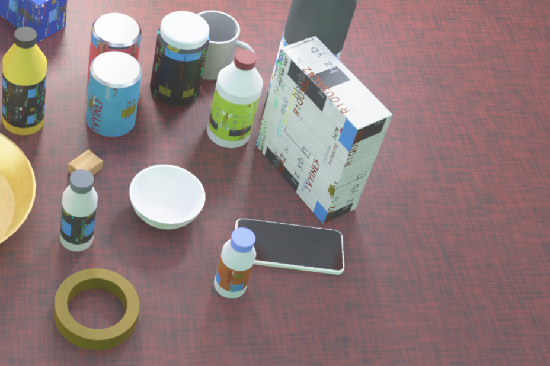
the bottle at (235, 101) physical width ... 0.06m
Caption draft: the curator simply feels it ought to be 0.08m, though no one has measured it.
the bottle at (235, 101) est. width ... 0.06m
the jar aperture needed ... 0.07m
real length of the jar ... 0.14m
